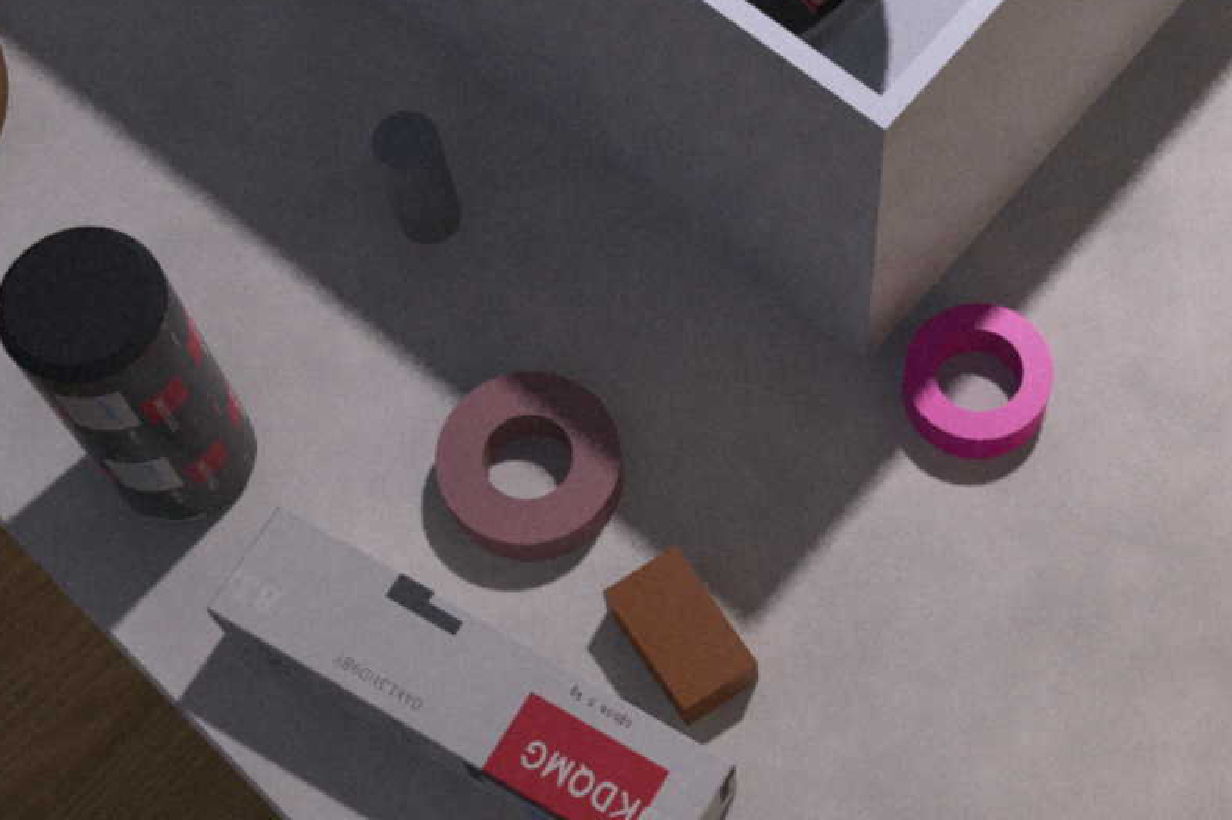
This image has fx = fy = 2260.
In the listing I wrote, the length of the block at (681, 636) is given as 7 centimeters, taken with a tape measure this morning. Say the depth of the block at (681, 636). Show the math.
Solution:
True span = 7.0 cm (from the question)
Edge pixels: (636, 570), (726, 700)
Span in the image = sqrt((726 - 636)**2 + (700 - 570)**2) = 158 px
Distance = focal length * true span / span in the image = 2260 * 7.0 / 158 = 100.1 cm
